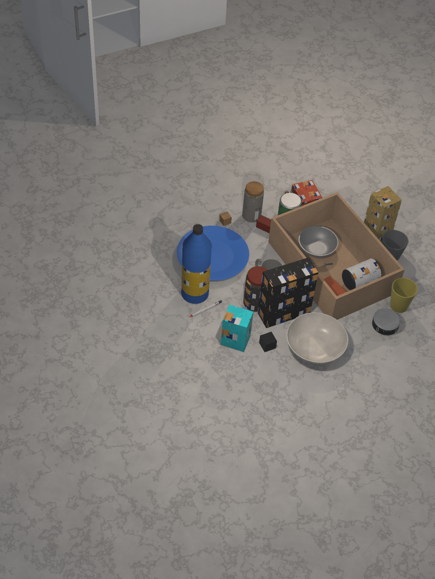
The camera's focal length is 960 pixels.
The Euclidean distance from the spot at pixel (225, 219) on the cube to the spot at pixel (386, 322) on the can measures 0.7 m.
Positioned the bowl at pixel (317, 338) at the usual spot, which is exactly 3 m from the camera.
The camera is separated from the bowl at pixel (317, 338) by 3 m.
